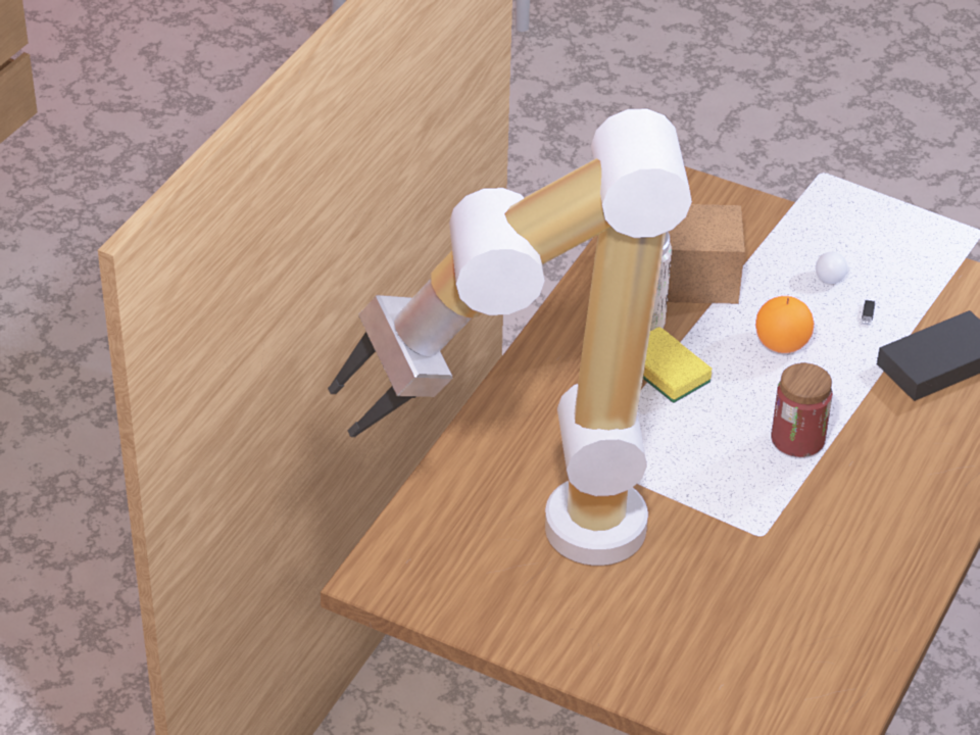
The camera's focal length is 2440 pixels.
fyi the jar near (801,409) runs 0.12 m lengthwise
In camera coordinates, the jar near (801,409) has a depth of 3.03 m.
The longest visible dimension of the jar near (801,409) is 0.12 m.
